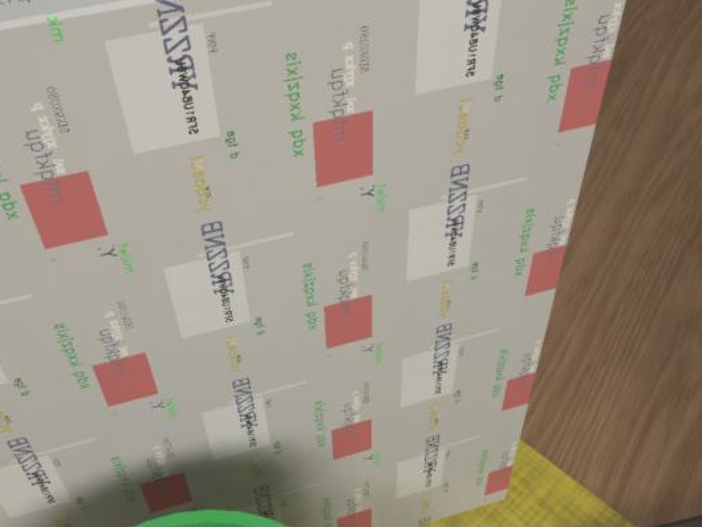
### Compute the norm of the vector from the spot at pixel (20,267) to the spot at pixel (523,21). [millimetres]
102 millimetres

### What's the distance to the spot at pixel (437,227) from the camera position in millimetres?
187 millimetres

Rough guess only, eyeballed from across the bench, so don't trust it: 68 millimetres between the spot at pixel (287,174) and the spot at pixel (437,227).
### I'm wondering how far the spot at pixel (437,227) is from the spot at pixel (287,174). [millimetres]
40 millimetres

